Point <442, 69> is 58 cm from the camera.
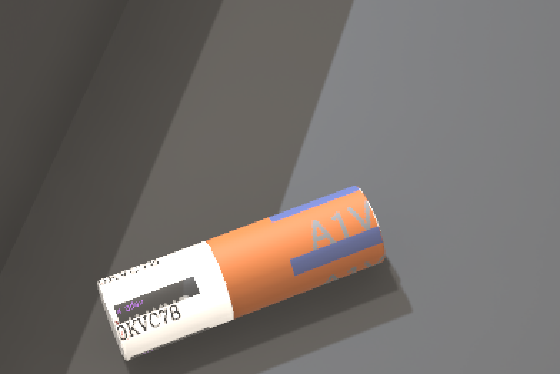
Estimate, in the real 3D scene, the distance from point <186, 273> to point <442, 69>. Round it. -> 13 cm
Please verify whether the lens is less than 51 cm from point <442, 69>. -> No
